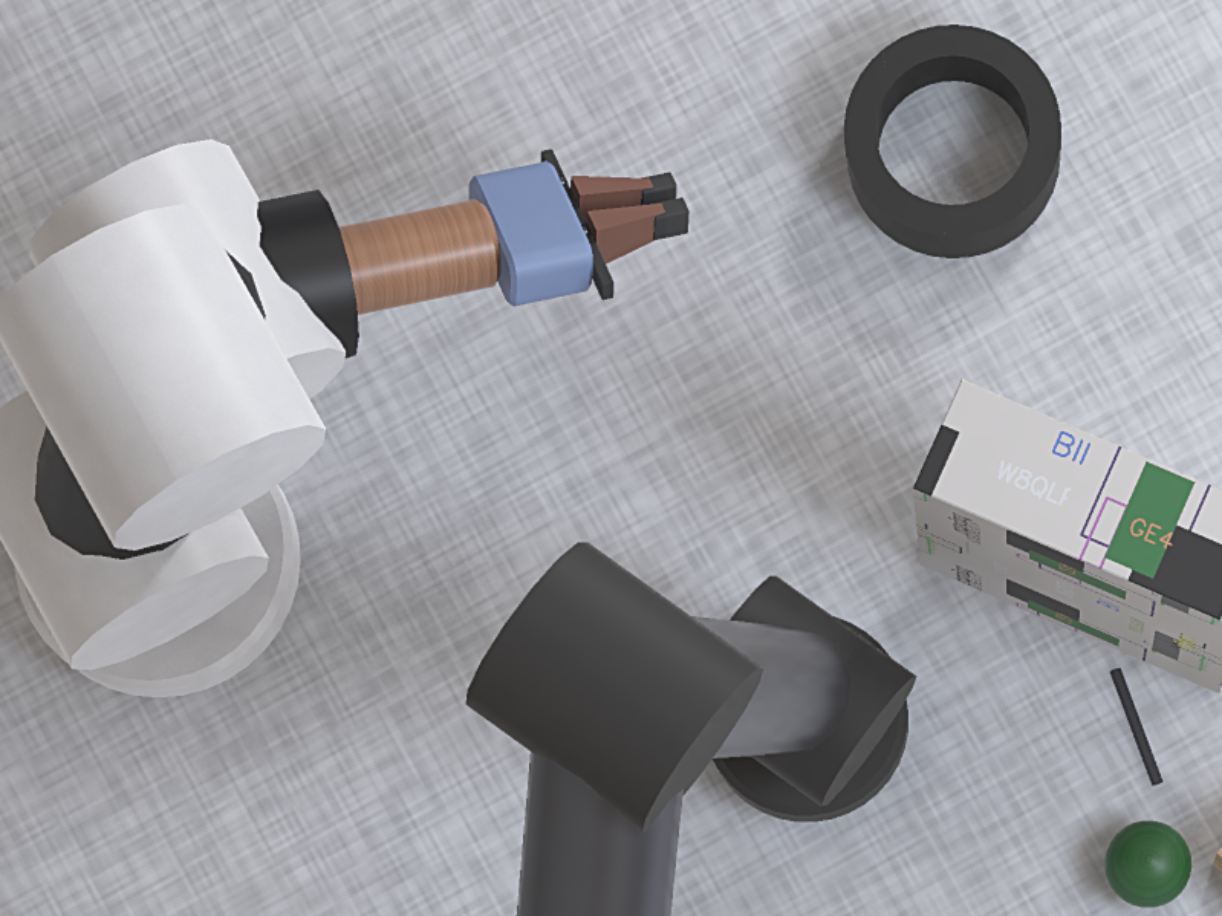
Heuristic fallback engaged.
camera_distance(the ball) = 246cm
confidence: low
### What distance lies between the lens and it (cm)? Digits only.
245

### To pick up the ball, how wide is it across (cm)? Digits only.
4

